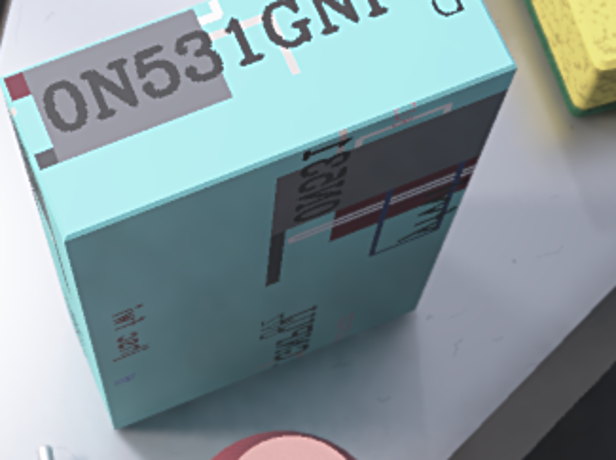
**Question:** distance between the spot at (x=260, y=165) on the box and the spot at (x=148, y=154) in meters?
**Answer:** 0.021

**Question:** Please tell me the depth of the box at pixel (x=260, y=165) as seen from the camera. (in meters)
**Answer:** 0.316

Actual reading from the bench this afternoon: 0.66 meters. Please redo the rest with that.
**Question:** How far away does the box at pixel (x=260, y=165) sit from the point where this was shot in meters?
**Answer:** 0.66

